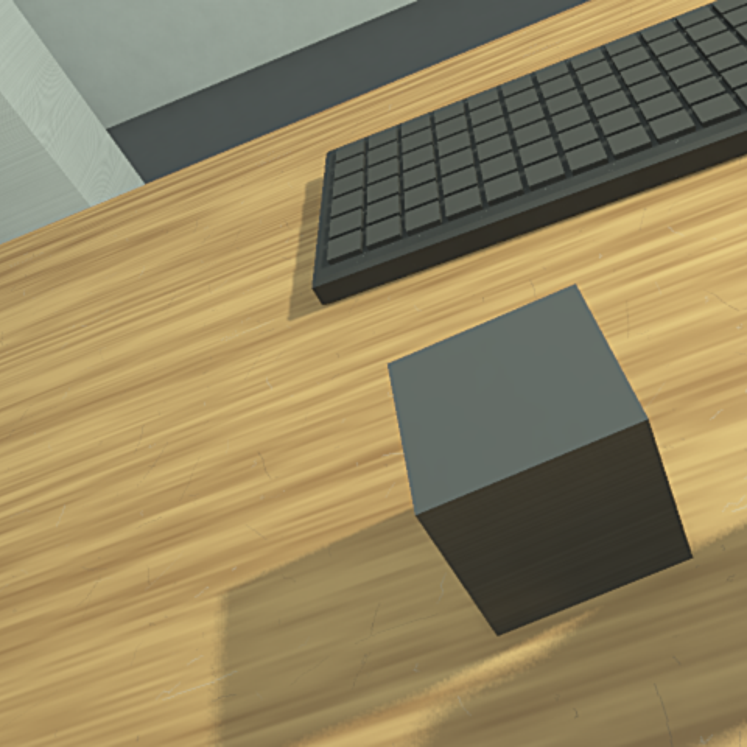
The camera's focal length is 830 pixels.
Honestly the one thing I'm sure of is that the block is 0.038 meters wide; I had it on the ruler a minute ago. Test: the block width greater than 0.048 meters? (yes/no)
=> no
